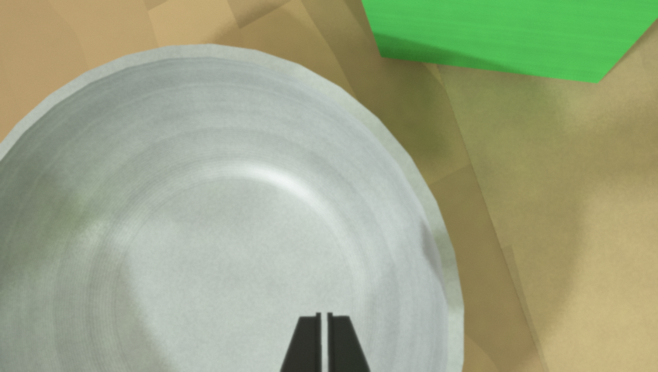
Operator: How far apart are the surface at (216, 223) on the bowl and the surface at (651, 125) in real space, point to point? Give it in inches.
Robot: 4.6 inches
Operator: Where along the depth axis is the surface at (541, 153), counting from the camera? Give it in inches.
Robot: 6 inches
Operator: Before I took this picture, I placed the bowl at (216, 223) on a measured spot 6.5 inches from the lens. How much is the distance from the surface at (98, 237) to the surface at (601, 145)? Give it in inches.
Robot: 5.4 inches
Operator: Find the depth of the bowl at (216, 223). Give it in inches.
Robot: 6.5 inches
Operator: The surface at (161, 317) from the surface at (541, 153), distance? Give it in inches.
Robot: 4.4 inches
